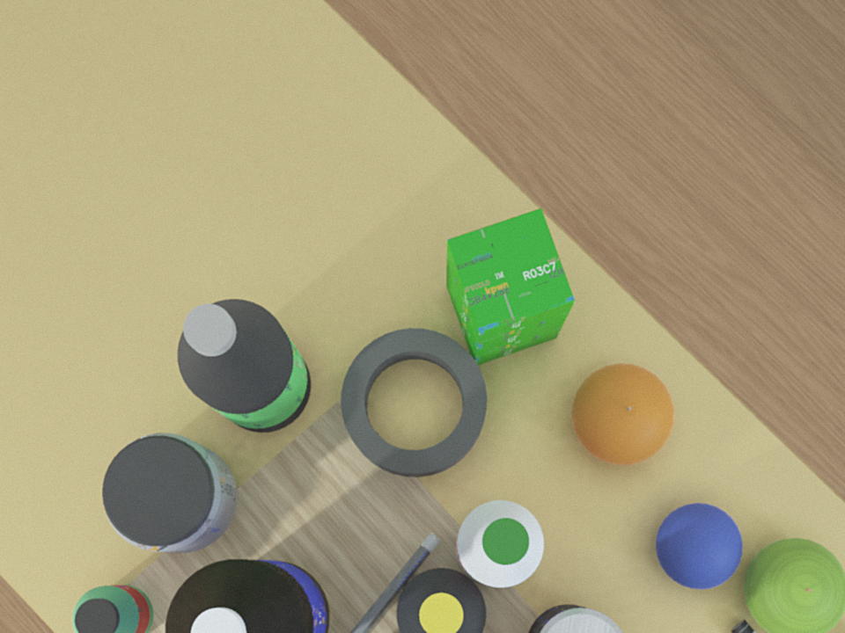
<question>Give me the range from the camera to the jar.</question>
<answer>111.3 cm</answer>
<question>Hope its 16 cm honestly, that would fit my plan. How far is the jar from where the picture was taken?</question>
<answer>111.3 cm</answer>
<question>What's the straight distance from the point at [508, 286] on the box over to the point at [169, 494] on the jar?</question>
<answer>28.4 cm</answer>
